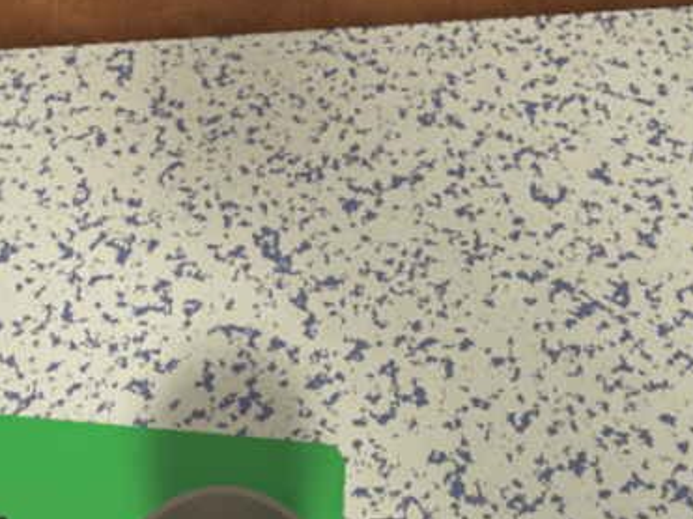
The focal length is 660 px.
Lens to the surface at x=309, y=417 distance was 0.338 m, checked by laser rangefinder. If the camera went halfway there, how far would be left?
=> That comes to 0.169 m.
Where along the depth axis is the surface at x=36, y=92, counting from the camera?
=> The camera is 0.423 m from the surface at x=36, y=92.
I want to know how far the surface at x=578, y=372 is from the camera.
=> The depth is 0.364 m.
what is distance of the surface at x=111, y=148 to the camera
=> Depth: 0.406 m.
